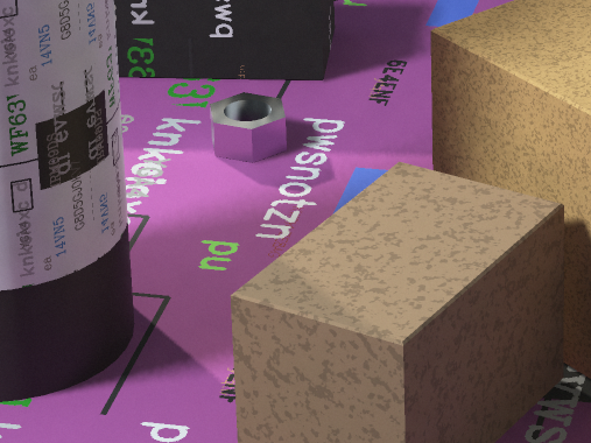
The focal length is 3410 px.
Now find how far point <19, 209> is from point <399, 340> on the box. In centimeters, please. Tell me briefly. Roughly 13.8cm.
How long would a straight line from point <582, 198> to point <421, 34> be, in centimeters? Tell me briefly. They're about 26.3cm apart.
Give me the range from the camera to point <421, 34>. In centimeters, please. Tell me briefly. Depth: 129.5cm.
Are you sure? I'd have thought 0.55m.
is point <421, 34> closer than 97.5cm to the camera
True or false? false
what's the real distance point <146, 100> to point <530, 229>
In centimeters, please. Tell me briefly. Close to 26.3cm.
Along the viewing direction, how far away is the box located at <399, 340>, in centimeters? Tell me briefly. The box located at <399, 340> sits about 97.2cm away.
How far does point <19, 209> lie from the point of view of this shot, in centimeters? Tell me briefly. Point <19, 209> sits about 104cm away.
